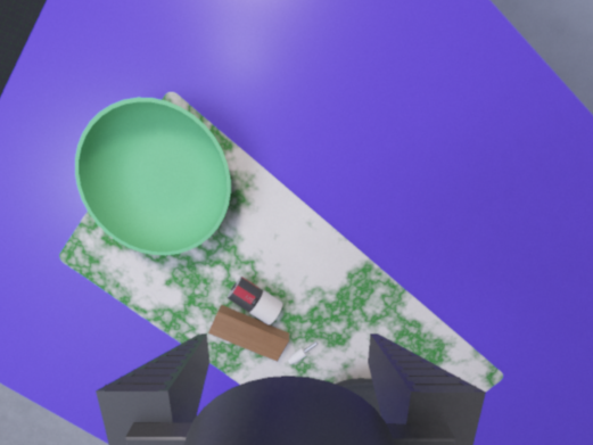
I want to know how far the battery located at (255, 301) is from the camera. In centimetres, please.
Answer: 29.1 cm.
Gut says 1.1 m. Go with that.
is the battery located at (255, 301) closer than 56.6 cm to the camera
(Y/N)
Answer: Y.
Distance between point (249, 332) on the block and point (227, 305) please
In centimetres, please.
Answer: 3.8 cm.
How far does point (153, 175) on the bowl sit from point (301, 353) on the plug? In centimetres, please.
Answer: 23.5 cm.
